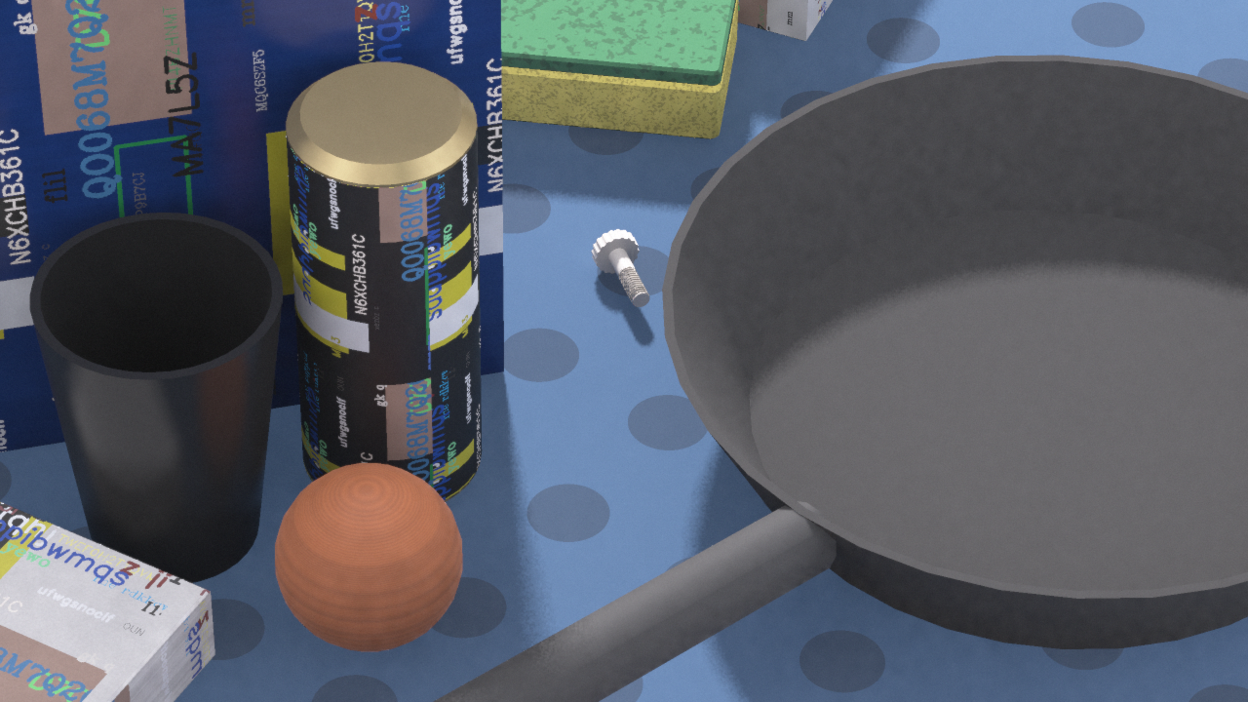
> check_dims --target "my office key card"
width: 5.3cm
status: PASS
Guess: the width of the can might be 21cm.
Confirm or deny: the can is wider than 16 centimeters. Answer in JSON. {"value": false}
